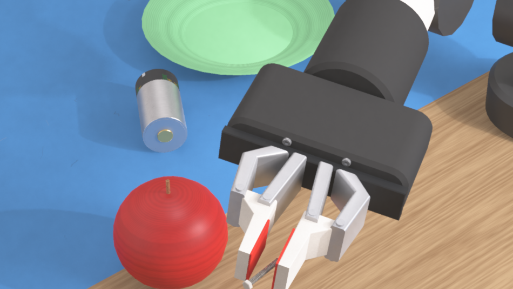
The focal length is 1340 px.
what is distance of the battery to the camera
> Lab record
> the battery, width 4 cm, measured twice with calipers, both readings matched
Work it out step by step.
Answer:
Real span = 4.0 cm (your figure)
Edges: (139, 114), (182, 106)
Span in pixels = √((182 − 139)² + (114 − 106)²) = 44 px
Depth = focal length × real span / span in pixels = 1340 × 4.0 / 44 = 121.8 cm
